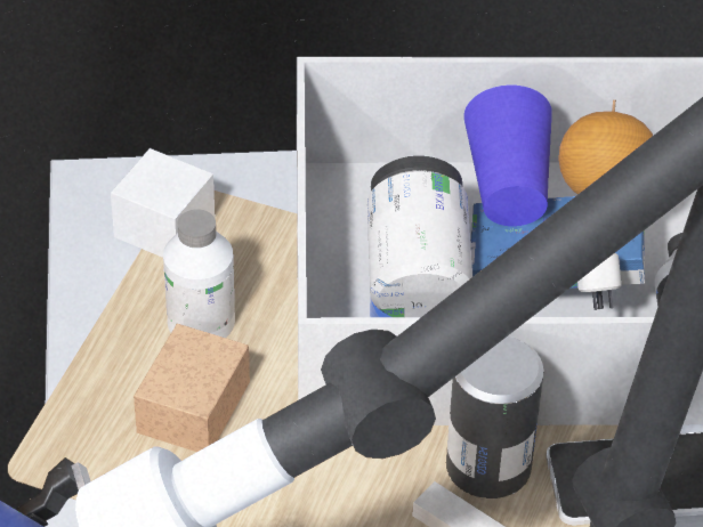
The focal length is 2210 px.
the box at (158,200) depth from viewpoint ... 1.82 m
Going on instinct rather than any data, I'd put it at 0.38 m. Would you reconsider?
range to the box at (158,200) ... 1.82 m
